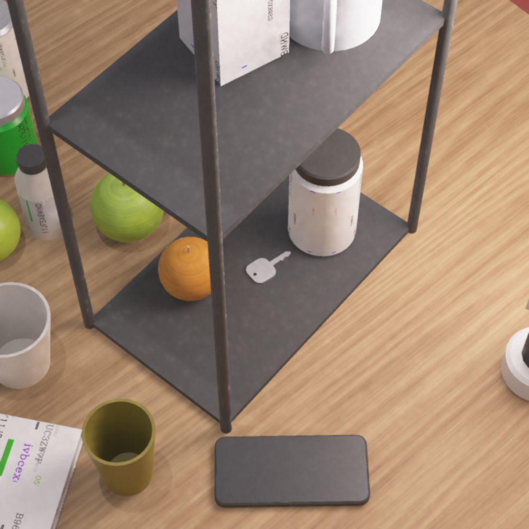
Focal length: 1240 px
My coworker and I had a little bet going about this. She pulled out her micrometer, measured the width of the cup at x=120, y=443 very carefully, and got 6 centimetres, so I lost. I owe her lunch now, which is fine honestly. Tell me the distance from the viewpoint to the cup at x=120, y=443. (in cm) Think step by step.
True span = 6.0 cm (as stated)
Opposite edges: (83, 444), (153, 449)
Span in pixels = sqrt((153 - 83)^2 + (449 - 444)^2) = 70 px
Distance = focal length * true span / span in pixels = 1240 * 6.0 / 70 = 106.3 cm
